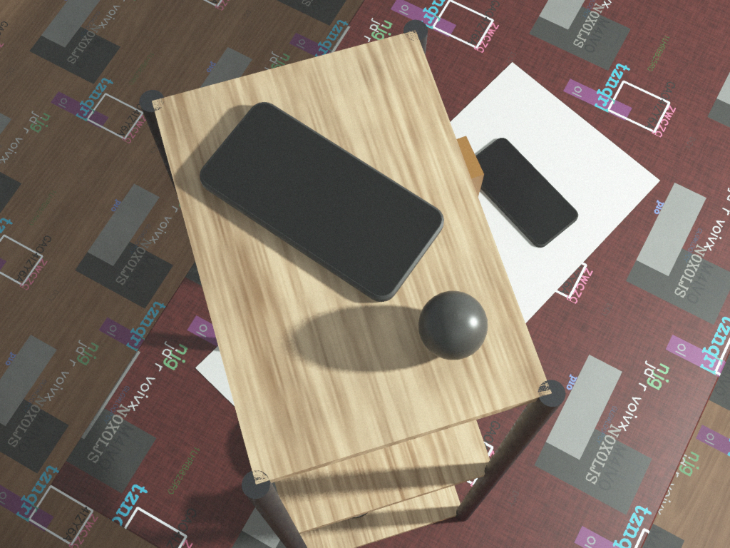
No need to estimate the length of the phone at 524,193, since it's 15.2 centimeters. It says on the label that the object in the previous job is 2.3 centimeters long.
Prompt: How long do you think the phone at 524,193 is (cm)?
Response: 15.2

